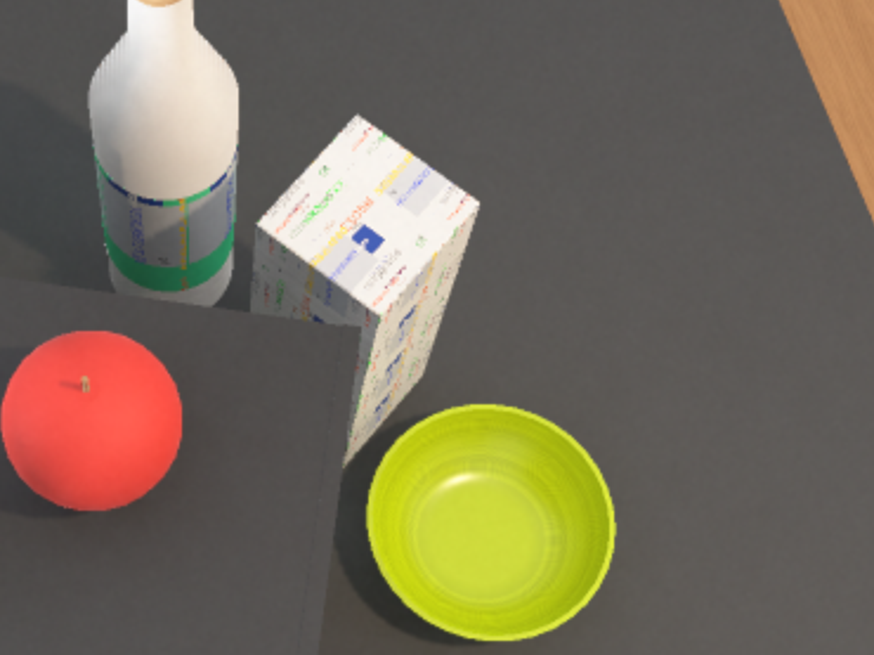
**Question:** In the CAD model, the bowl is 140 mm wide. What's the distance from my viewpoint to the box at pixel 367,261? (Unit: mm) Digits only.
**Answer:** 781

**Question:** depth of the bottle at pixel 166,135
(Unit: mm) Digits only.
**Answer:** 818

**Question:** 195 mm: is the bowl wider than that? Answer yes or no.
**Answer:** no

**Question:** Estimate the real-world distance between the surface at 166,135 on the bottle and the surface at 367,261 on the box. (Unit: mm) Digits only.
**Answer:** 125

